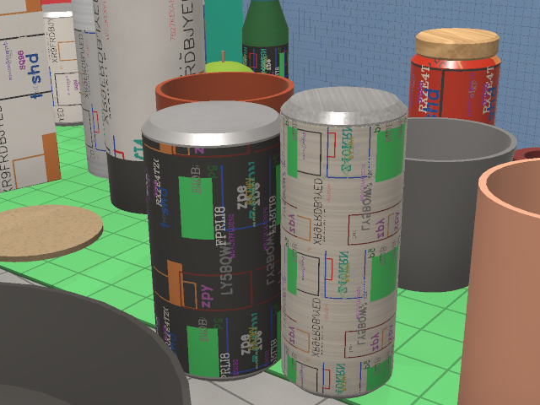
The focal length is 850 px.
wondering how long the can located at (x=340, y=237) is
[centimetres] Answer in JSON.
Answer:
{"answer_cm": 13.8}
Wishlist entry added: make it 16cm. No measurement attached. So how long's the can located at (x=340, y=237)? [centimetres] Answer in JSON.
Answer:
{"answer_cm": 13.8}
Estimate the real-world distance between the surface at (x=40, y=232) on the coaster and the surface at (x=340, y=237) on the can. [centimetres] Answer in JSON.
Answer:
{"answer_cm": 28.3}
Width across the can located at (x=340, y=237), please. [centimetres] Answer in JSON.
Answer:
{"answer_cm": 5.1}
